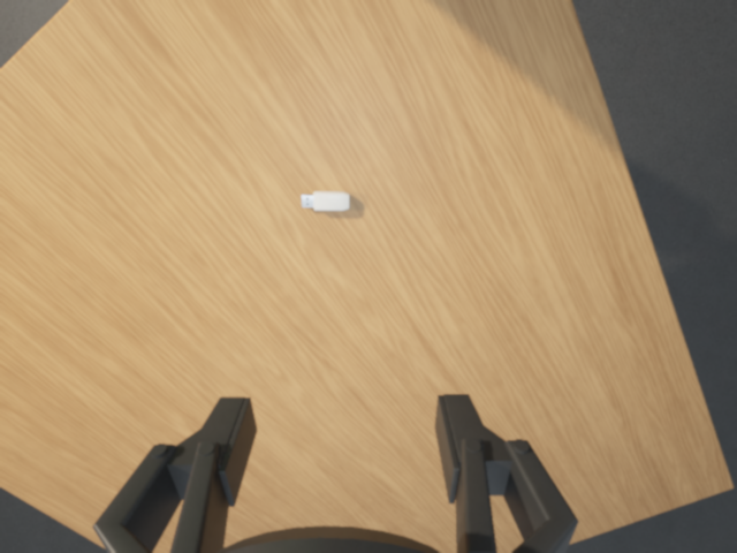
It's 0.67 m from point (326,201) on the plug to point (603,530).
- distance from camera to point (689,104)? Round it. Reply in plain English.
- Along the camera's viewing axis, point (689,104) is 1.12 m out.
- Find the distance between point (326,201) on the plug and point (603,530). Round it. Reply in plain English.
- Straight-line distance, point (326,201) on the plug to point (603,530): 0.67 m.
